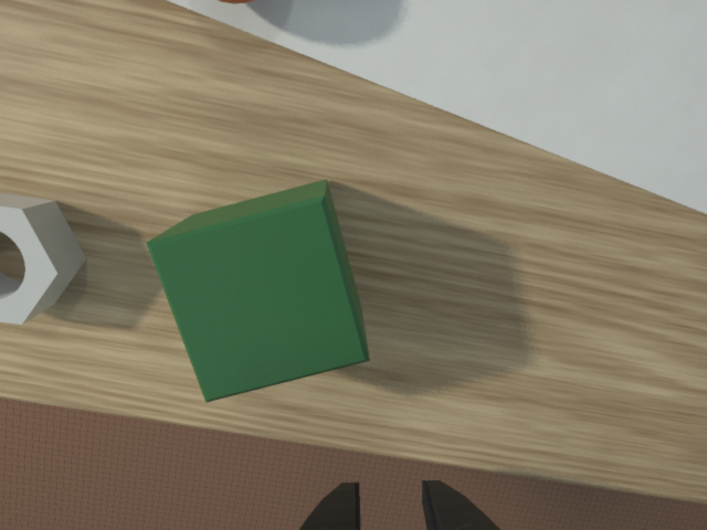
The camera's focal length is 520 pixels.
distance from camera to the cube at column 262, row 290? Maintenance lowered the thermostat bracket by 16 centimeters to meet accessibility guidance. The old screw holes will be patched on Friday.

Approx. 11.6 centimeters

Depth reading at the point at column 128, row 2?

Approx. 13.7 centimeters

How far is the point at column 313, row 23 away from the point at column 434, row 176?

Approx. 5.4 centimeters

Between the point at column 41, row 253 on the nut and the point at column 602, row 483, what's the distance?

Approx. 19.3 centimeters

